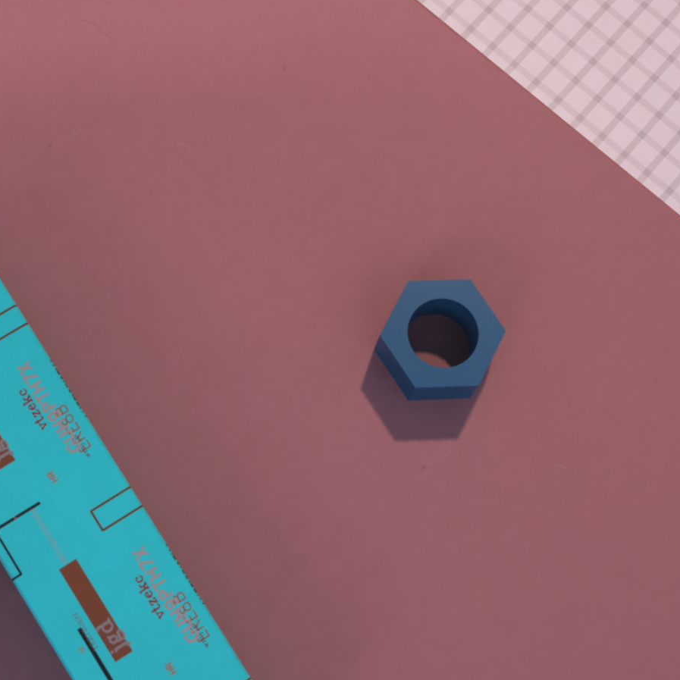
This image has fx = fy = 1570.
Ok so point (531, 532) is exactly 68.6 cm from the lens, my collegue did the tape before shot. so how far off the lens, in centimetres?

68.6 cm

